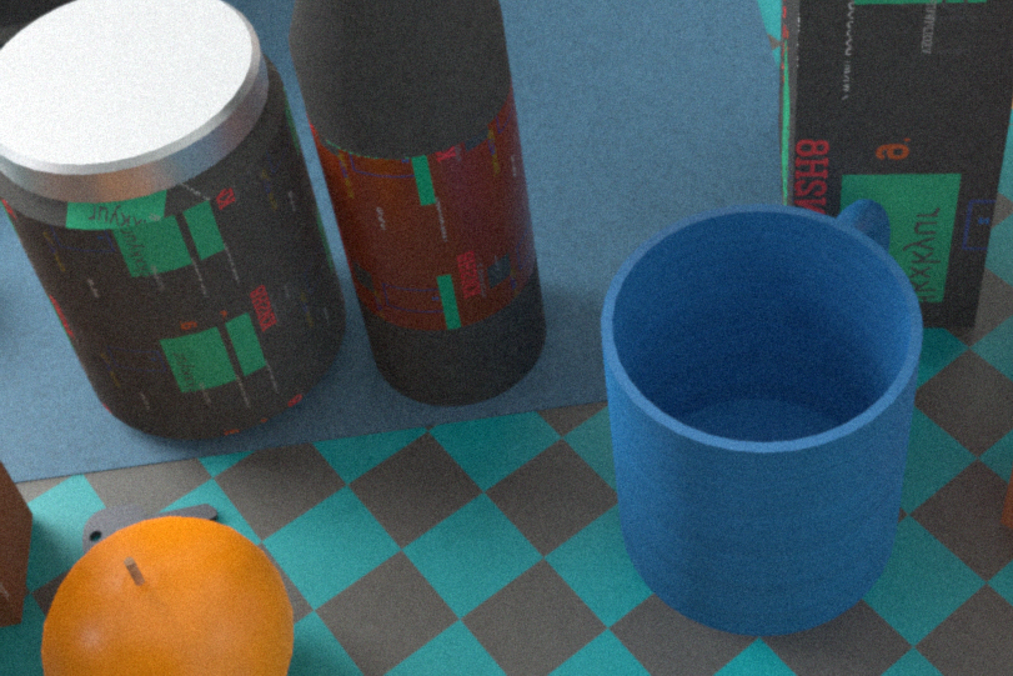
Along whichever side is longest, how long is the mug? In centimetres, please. About 12.5 cm.
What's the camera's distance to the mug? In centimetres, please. About 49.1 cm.
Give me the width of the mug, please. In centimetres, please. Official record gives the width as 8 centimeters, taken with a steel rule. 8 cm.
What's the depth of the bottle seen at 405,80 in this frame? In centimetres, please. About 41.1 cm.
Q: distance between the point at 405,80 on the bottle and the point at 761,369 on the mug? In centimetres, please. About 15.6 cm.
